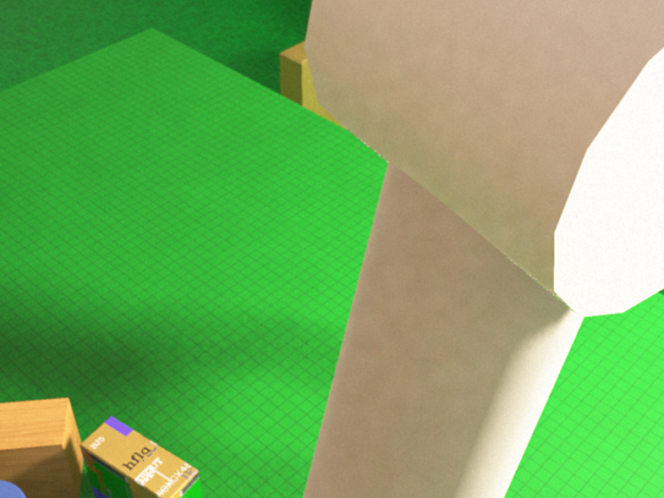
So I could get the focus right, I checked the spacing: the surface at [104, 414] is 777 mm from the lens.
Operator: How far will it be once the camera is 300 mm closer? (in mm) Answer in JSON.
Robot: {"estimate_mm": 477}
